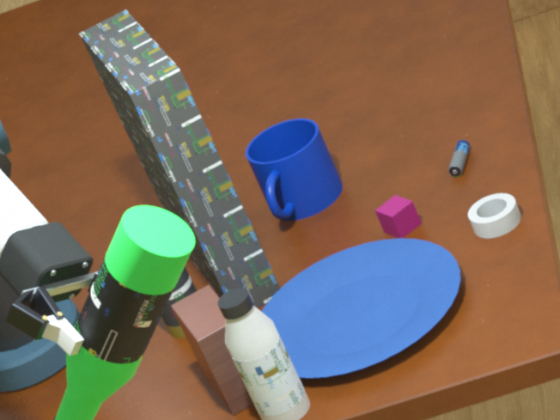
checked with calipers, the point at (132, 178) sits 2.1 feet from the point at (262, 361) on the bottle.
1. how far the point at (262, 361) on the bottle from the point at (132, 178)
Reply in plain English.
I get 2.1 feet.
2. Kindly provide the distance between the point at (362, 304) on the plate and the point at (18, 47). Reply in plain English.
It comes to 3.5 feet.
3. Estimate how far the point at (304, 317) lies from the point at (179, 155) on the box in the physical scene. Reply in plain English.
I get 0.7 feet.
